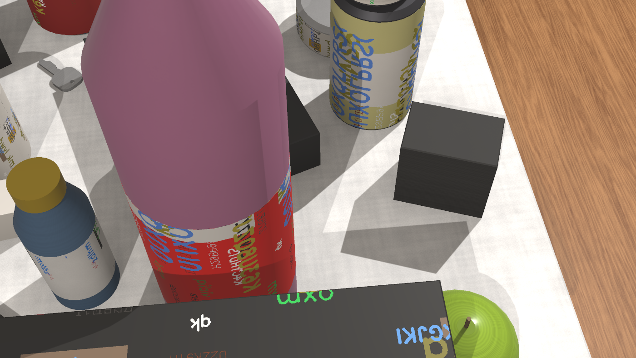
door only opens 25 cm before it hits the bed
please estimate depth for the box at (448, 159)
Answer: 52 cm
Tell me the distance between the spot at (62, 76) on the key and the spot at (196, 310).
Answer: 37 cm
